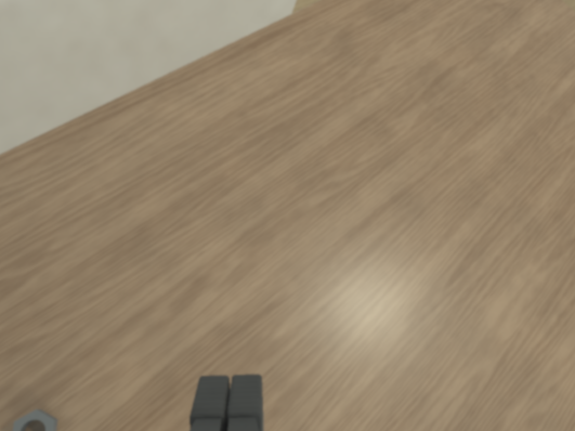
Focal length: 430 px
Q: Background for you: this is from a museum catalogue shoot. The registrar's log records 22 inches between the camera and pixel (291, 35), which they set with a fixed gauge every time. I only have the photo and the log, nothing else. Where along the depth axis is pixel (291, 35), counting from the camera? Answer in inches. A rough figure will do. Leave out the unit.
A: 22
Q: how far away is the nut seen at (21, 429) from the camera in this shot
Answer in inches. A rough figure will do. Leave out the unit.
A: 12
